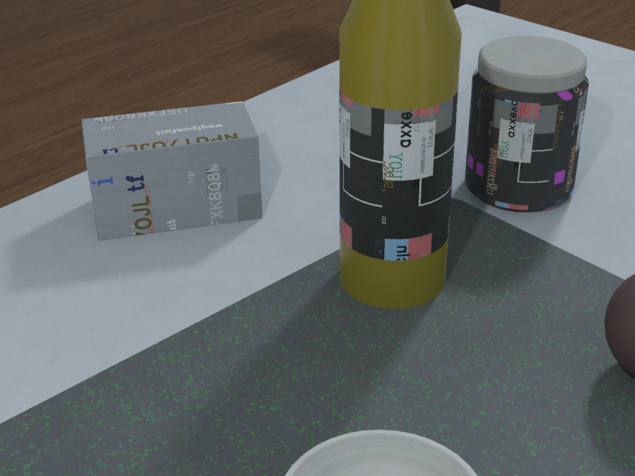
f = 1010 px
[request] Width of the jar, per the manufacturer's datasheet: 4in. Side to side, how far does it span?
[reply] 4in
